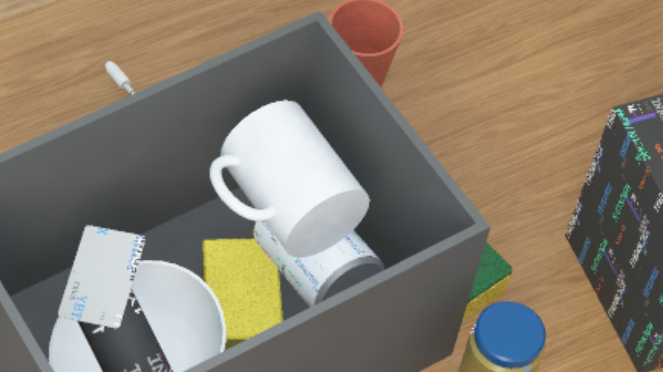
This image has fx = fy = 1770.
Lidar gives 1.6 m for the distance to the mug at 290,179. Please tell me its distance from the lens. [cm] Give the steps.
Depth = 160.0 cm (from the question)
So the depth is 160.0 cm.
